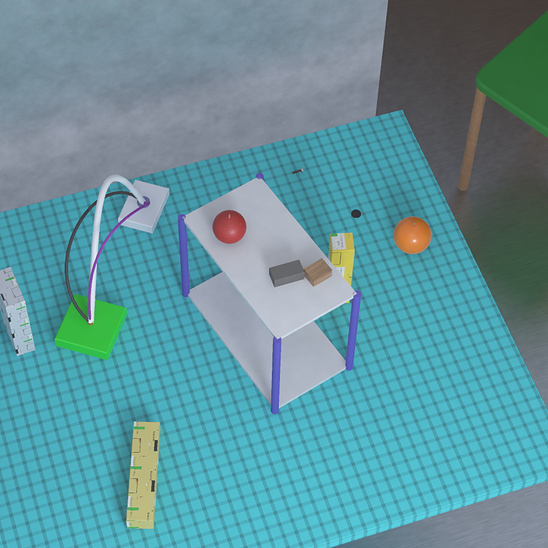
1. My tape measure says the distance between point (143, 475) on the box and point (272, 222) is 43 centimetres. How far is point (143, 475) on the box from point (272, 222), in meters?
0.43 m.
